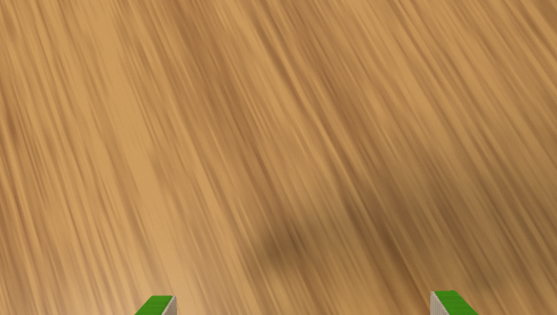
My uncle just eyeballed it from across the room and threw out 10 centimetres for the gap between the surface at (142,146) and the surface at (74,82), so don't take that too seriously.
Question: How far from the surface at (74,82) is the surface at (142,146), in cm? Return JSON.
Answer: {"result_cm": 6.3}

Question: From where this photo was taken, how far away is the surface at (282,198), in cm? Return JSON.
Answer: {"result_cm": 21.2}

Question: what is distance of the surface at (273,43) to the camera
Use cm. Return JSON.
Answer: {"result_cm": 22.4}

